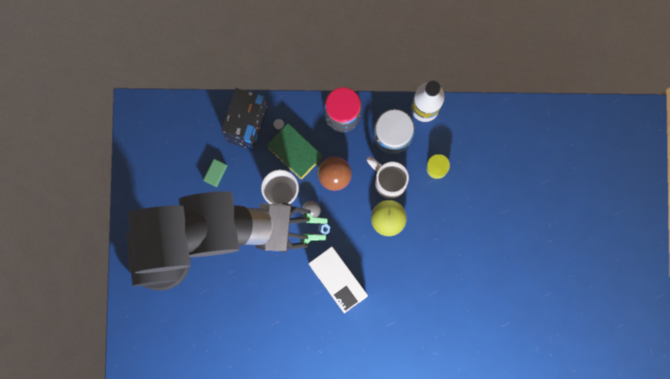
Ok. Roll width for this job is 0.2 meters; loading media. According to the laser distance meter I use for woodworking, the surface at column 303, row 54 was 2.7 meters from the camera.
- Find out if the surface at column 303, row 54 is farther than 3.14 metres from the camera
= no
